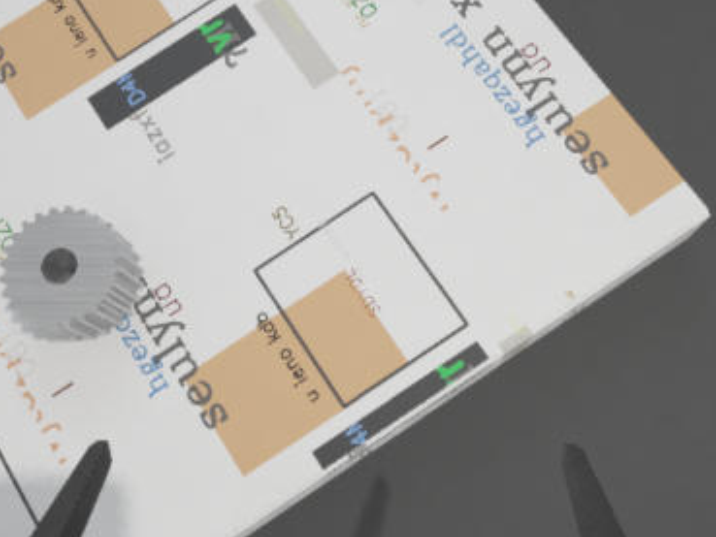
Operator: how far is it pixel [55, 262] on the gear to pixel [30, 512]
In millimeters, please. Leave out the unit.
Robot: 56
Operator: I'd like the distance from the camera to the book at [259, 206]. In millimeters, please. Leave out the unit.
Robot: 202
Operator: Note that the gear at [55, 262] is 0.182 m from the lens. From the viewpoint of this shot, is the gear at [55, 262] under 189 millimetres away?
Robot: Yes
